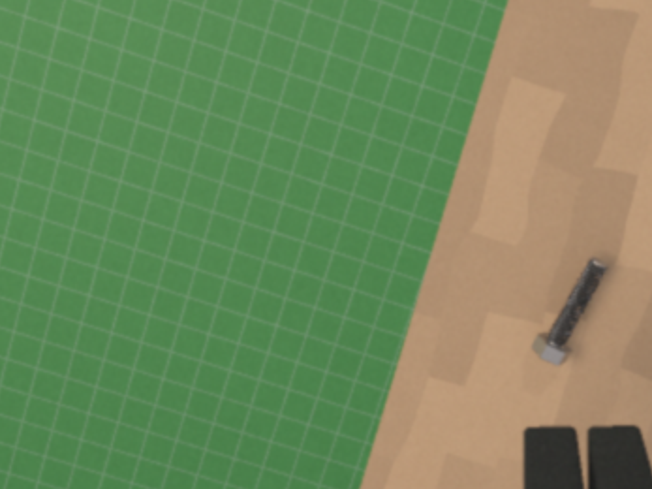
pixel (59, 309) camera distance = 26.6 cm.
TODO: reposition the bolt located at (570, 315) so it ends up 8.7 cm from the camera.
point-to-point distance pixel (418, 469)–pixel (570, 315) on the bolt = 6.6 cm.
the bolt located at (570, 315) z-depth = 23.3 cm.
